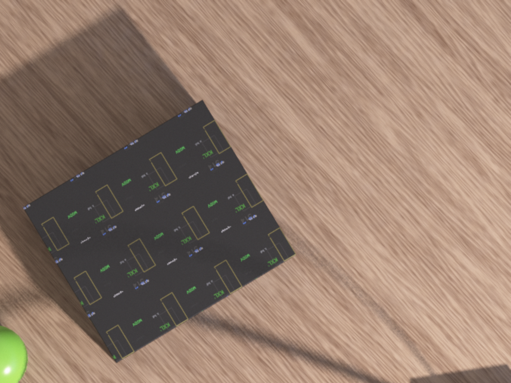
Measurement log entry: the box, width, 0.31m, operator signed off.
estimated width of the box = 0.31m.
